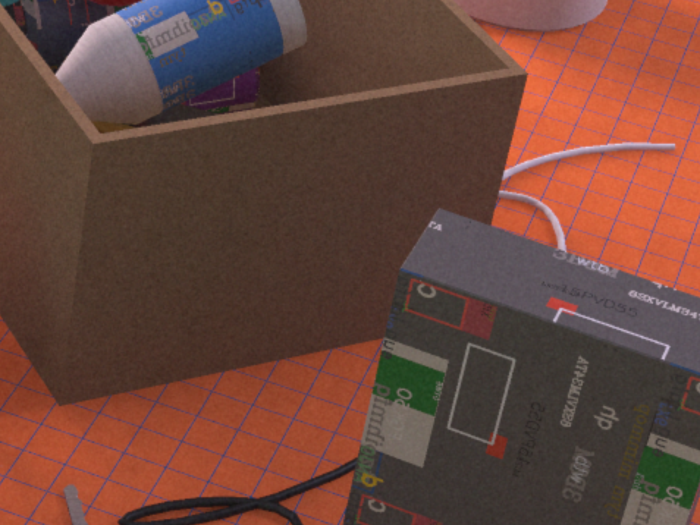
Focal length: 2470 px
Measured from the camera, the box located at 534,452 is 114.7cm away.
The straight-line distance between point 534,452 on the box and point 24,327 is 33.2cm.
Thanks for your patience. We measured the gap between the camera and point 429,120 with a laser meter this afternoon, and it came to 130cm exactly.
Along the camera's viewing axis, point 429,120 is 130cm out.
